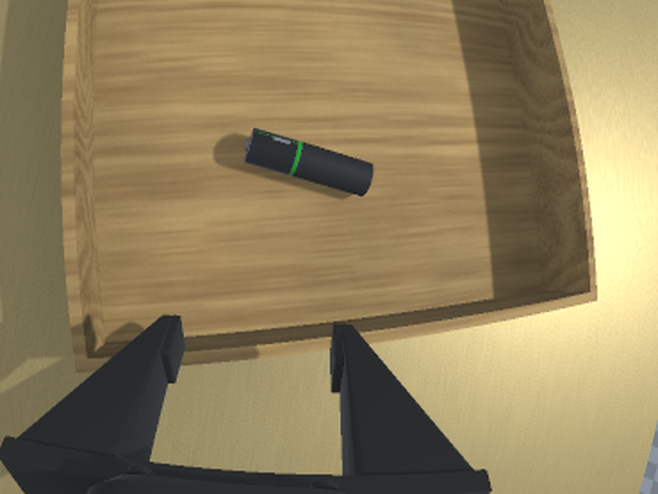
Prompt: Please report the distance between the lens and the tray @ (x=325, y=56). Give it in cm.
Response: 20.3

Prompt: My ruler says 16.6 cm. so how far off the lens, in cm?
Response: 16.6

